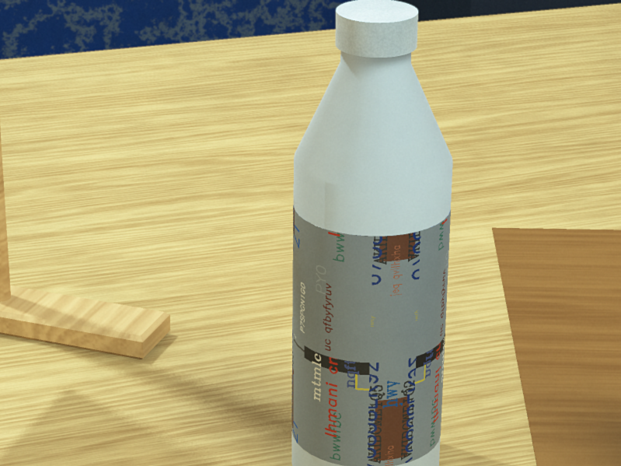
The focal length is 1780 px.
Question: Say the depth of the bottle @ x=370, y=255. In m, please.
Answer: 0.653

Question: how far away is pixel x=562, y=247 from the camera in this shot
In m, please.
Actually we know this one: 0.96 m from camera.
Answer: 0.96

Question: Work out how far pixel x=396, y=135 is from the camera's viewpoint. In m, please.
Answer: 0.672

